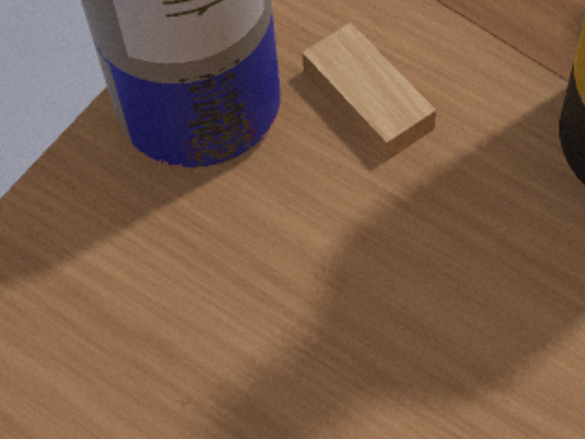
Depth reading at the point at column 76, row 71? About 1.614 meters.
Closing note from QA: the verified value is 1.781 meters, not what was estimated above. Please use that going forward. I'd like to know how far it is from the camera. 1.781 meters.
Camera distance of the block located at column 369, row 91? About 0.53 meters.
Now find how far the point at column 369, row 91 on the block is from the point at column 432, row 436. About 0.15 meters.
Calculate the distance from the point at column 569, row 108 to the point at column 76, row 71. About 1.351 meters.
